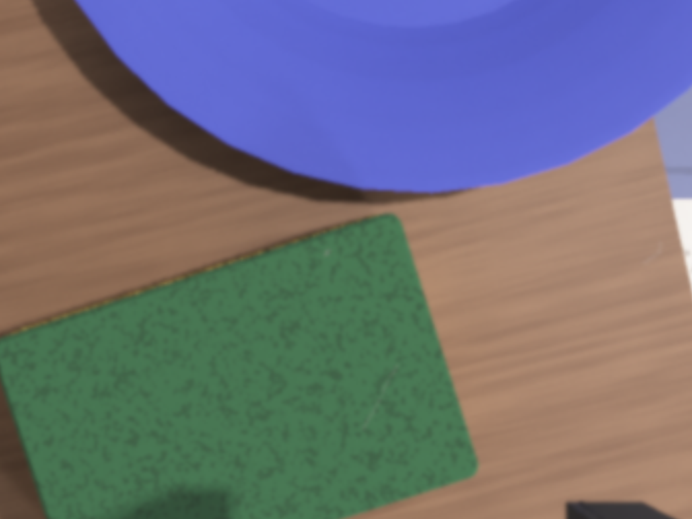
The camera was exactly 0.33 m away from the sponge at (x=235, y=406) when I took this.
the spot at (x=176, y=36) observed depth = 0.34 m.
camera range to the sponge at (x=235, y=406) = 0.33 m.
